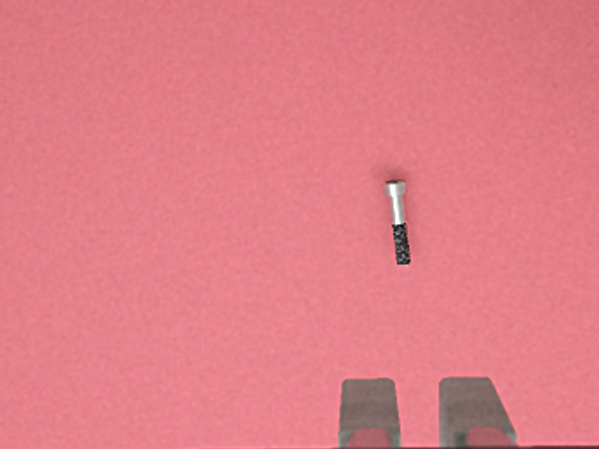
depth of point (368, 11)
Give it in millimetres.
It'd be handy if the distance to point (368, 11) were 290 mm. 383 mm
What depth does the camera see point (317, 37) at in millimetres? 387 mm
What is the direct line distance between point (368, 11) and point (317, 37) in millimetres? 29 mm
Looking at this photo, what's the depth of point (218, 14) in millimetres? 389 mm
